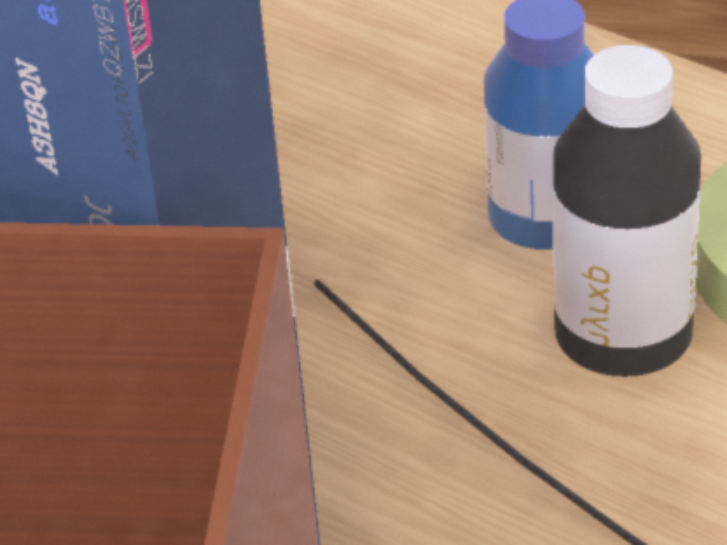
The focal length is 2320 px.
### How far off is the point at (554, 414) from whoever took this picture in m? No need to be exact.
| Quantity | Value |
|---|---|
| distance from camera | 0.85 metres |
0.85 metres

